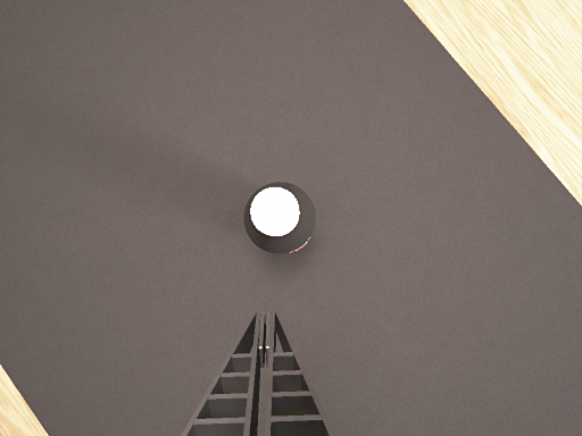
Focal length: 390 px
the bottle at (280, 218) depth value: 23.8 centimetres
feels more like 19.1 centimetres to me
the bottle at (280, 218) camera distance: 23.8 centimetres
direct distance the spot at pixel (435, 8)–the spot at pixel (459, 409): 111.8 centimetres
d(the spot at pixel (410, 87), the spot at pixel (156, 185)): 28.3 centimetres
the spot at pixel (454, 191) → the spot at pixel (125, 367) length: 37.6 centimetres
